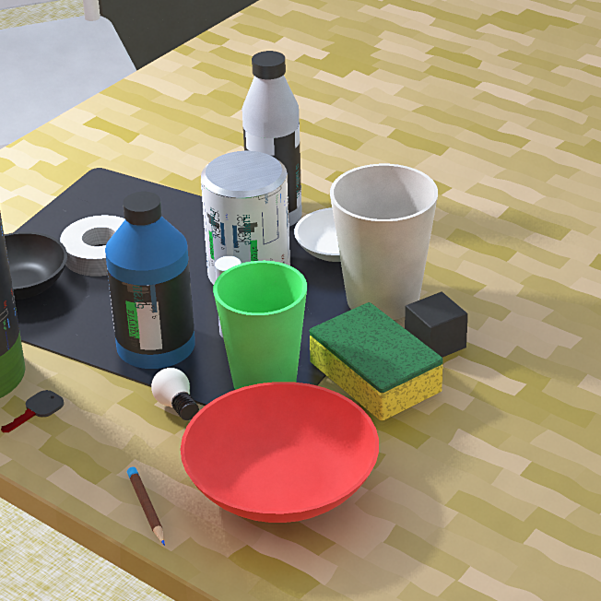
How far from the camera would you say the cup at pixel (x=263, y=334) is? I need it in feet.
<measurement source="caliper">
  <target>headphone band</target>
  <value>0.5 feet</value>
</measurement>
4 feet.
